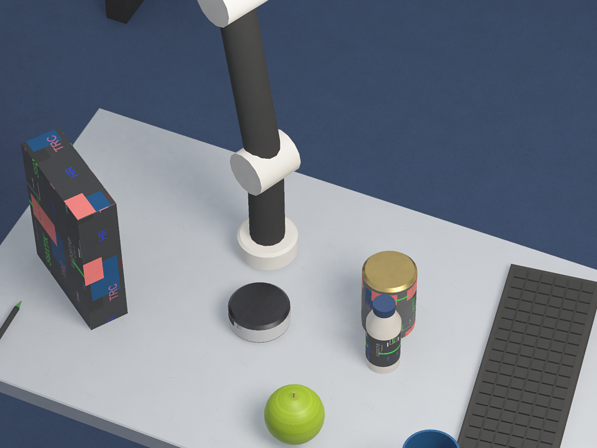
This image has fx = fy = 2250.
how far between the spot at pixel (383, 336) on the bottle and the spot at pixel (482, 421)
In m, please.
~0.17 meters.
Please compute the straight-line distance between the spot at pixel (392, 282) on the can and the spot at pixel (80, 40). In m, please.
~1.57 meters.
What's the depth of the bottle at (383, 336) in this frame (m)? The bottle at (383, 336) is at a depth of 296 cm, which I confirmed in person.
2.96 meters.
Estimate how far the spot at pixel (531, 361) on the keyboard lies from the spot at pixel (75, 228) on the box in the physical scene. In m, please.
~0.63 meters.
